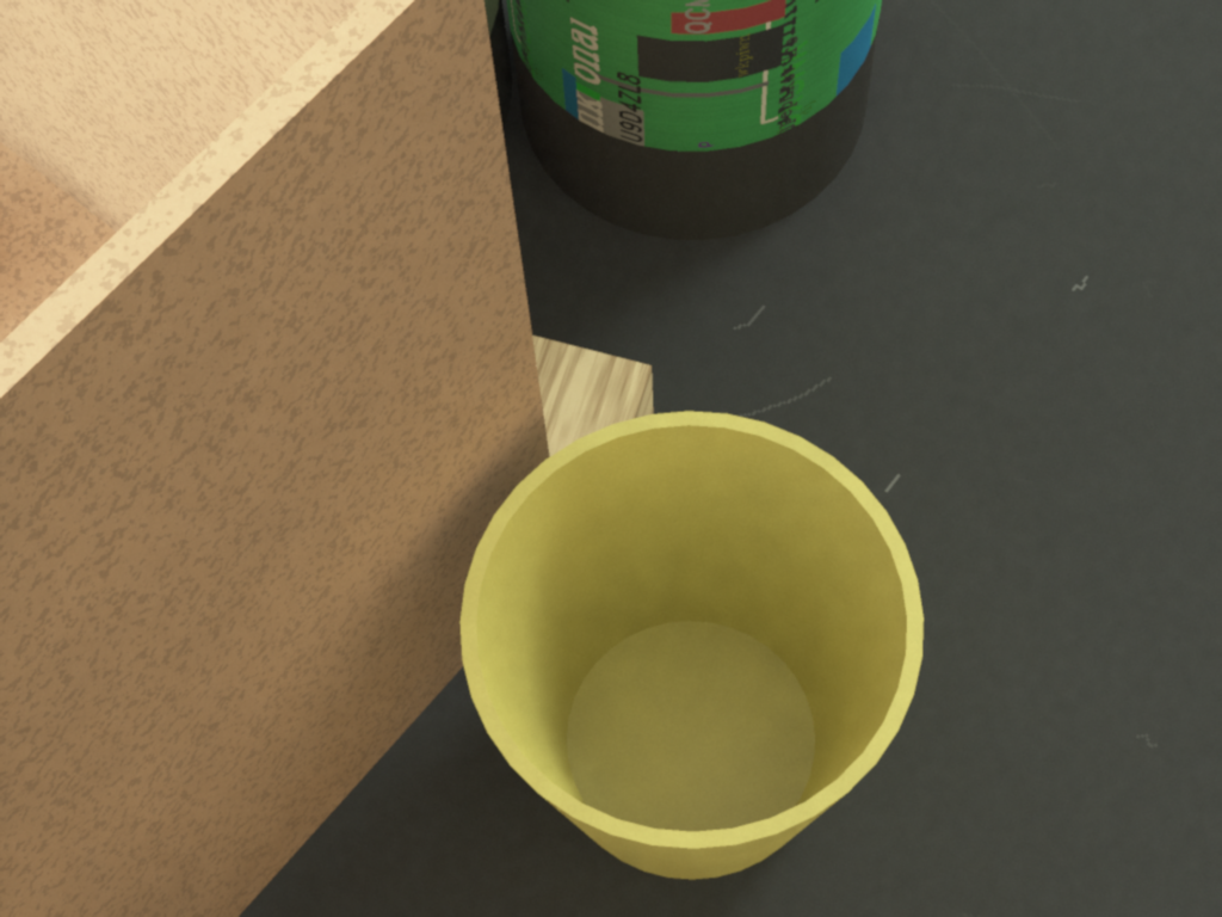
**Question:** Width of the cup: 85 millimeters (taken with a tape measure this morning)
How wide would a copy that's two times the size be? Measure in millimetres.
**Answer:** That would be 170 millimeters.

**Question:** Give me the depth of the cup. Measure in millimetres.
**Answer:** The camera is 467 millimeters from the cup.

